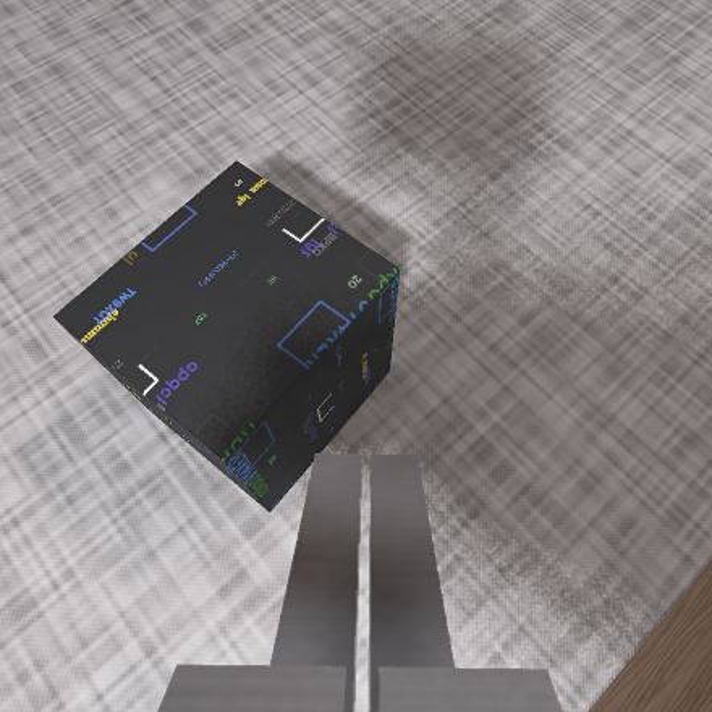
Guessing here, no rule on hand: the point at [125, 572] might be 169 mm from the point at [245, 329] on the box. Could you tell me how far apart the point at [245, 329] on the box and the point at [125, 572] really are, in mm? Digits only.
141
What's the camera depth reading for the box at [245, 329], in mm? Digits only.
202
